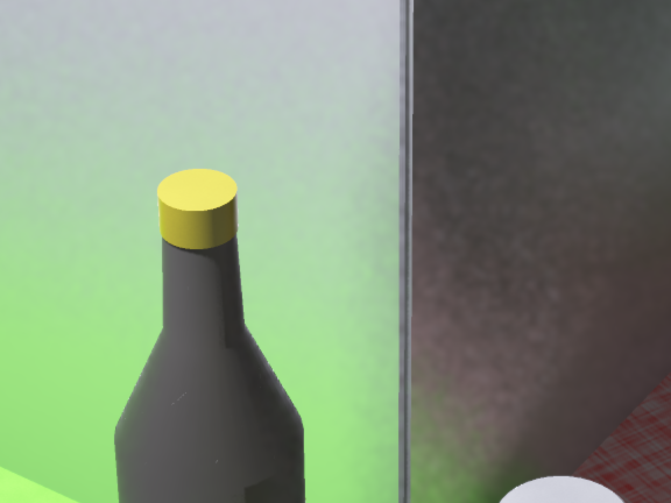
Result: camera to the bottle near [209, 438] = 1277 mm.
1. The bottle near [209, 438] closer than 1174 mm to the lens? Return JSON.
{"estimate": false}
